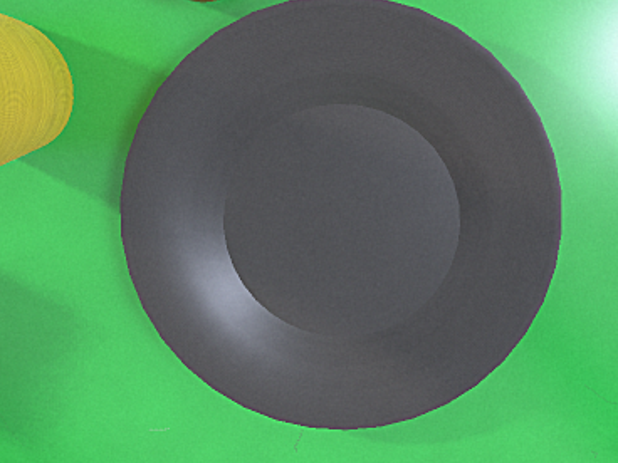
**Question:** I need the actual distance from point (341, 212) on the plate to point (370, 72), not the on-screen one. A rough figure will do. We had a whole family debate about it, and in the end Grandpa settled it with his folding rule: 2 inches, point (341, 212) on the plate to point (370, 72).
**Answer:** 2 inches

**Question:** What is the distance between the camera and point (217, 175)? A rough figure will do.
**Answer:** 10 inches

